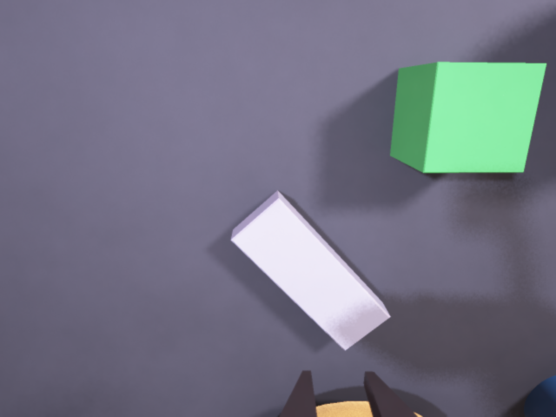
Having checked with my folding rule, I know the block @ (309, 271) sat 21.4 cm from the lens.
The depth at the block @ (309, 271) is 21.4 cm.
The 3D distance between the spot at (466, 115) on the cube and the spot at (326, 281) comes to 11.3 cm.
